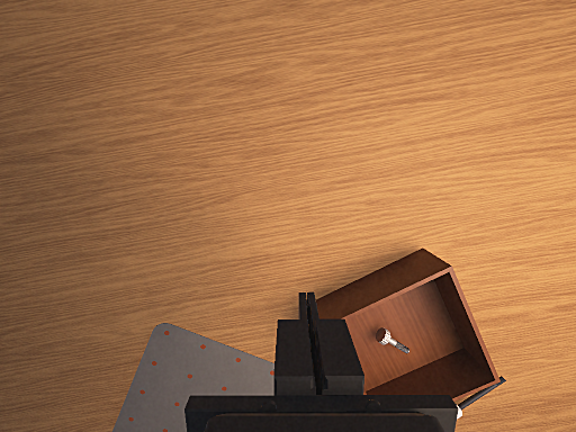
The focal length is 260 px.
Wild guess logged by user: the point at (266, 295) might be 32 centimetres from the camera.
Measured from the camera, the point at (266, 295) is 25.2 centimetres away.
